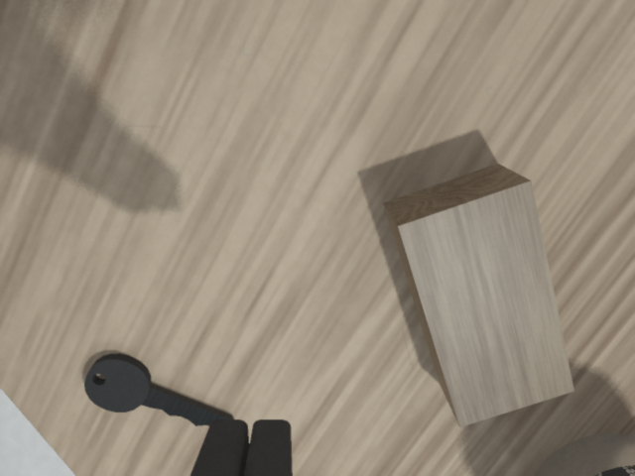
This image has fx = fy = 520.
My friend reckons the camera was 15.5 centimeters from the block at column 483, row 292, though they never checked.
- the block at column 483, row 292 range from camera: 13.6 centimeters
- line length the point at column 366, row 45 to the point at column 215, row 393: 11.3 centimeters
